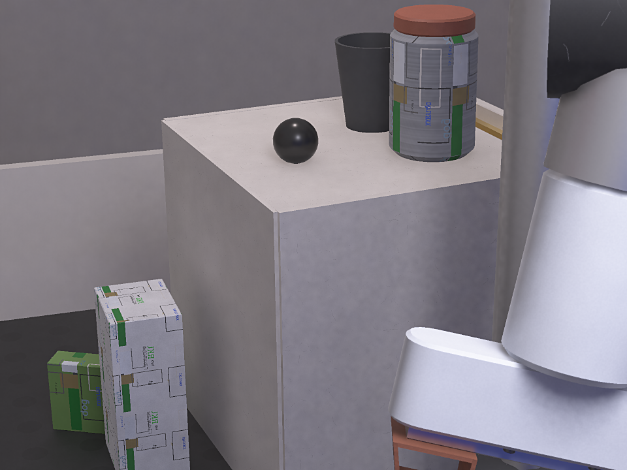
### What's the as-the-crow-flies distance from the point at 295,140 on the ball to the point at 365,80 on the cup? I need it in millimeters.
about 123 millimetres

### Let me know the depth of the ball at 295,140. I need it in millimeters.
about 1121 millimetres

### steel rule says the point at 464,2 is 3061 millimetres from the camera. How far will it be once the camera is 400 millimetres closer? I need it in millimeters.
2661 millimetres

